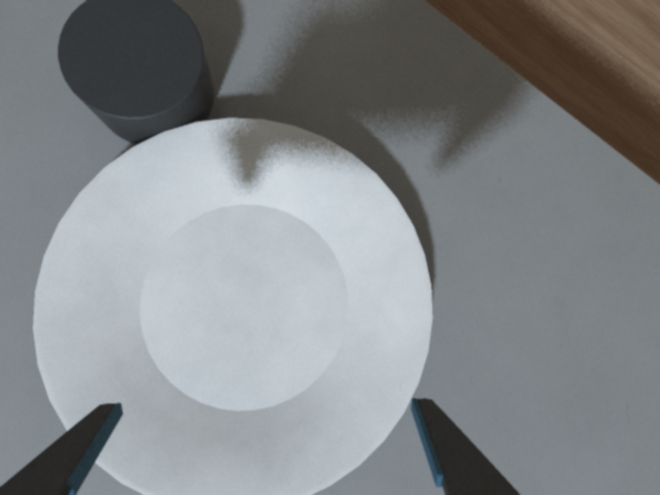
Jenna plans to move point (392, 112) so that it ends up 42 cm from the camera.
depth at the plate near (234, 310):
22 cm
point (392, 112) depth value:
25 cm
